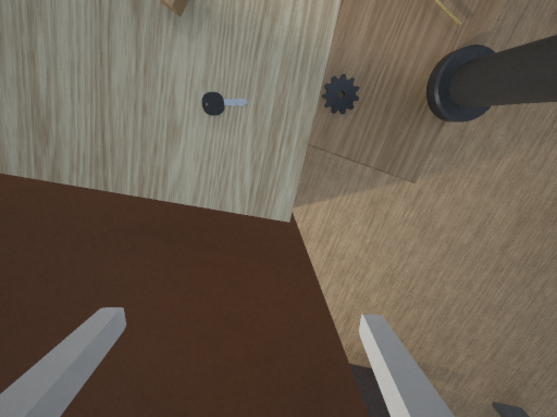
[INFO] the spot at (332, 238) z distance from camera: 134 centimeters
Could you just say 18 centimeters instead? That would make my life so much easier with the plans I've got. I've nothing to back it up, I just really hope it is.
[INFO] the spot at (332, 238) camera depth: 134 centimeters
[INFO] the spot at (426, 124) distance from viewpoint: 36.2 centimeters
